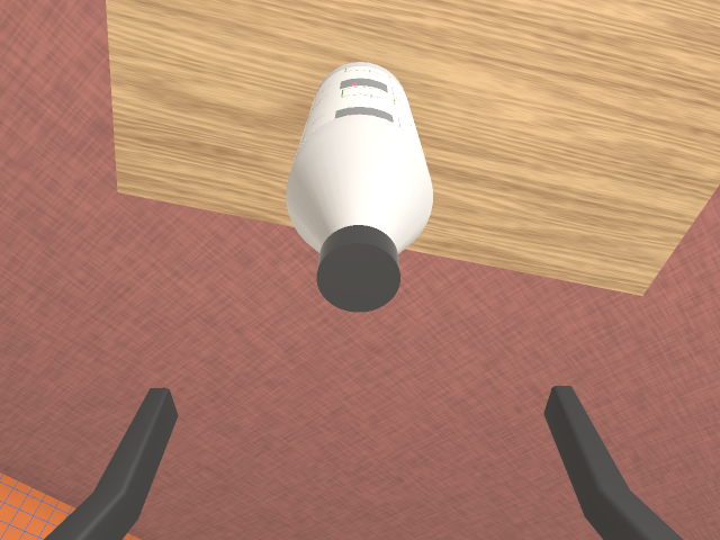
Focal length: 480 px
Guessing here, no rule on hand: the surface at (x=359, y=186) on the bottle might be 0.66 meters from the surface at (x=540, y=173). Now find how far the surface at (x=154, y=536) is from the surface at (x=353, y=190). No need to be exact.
Roughly 0.69 meters

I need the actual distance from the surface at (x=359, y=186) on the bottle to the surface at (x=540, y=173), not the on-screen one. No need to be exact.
Roughly 0.23 meters

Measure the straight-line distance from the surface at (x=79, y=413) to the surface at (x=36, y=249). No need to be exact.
Roughly 0.21 meters

